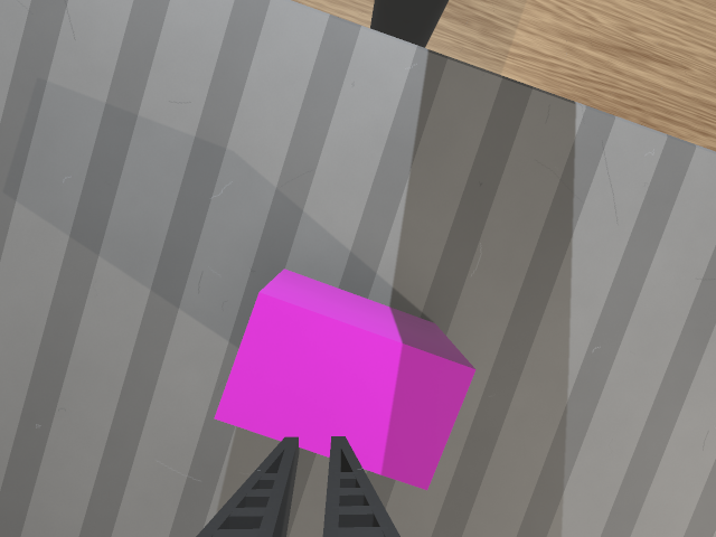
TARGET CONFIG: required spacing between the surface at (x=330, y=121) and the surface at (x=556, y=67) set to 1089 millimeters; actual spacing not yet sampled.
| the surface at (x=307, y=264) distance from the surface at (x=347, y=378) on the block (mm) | 91 |
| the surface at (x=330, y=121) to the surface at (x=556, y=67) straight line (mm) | 941 |
